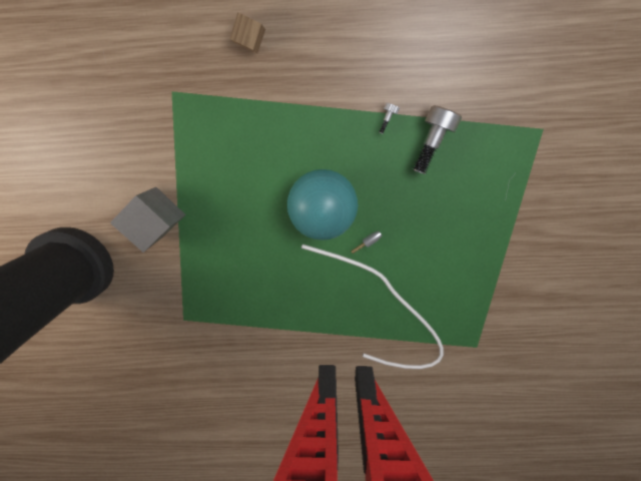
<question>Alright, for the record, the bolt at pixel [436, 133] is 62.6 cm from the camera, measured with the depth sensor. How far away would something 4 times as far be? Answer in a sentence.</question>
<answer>Going by the figure you gave, it's 250.4 cm.</answer>
